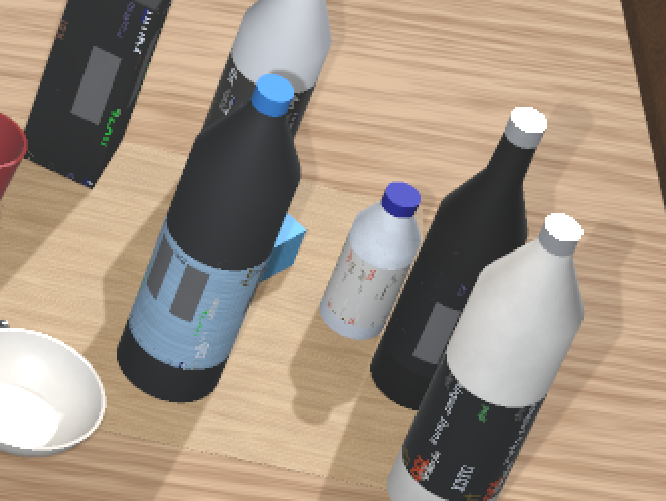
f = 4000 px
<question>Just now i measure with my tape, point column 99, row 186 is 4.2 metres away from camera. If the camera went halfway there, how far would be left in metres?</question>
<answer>2.1 metres</answer>
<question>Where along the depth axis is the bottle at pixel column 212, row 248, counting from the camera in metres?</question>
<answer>Around 3.9 metres</answer>
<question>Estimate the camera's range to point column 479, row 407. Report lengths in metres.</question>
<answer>Around 3.9 metres</answer>
